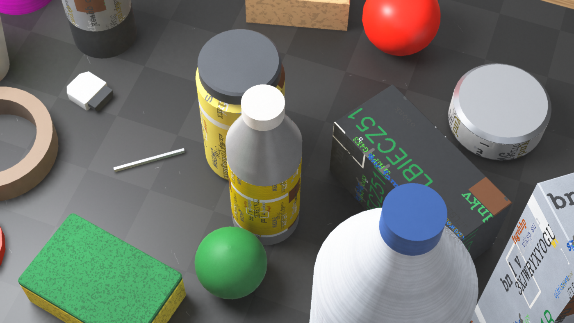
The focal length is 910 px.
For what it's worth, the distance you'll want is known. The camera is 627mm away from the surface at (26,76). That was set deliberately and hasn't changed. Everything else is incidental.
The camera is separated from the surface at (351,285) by 340mm.
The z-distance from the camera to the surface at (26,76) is 627mm.
